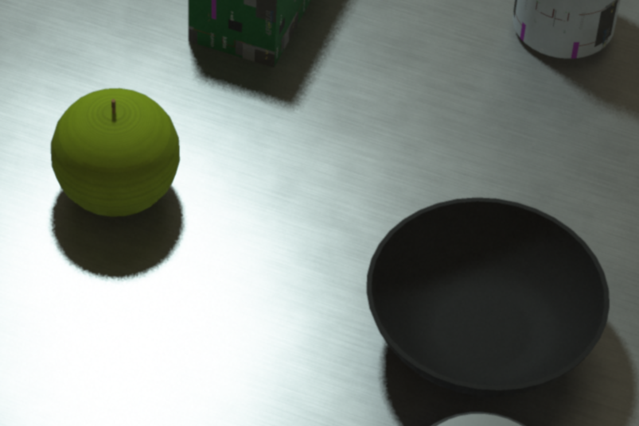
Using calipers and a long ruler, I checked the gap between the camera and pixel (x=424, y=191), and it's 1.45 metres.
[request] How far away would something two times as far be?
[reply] Going by the figure you gave, it's 2.9 metres.
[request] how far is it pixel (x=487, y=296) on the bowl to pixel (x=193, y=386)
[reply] 0.19 metres
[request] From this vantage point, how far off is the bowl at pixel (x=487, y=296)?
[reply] The depth is 1.39 metres.
